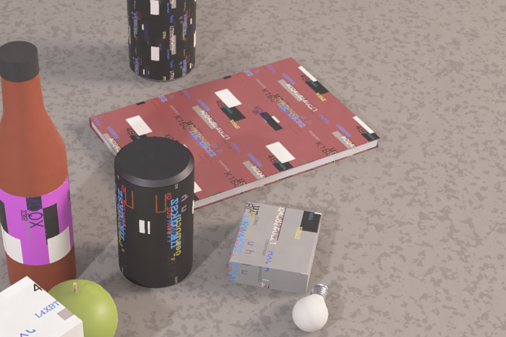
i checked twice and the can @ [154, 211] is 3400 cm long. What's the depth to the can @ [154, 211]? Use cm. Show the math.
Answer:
3400 cm can't be right, so I'll go by the picture.
Actual size ~ 13.2 cm
Edge pixels: (154, 136), (154, 287)
Size in the image = 287 - 136 = 151 px
Focal length ~ 1060 px
Distance from the camera = focal length * actual size / size in the image = 1060 * 13.2 / 151 = 92.7 cm
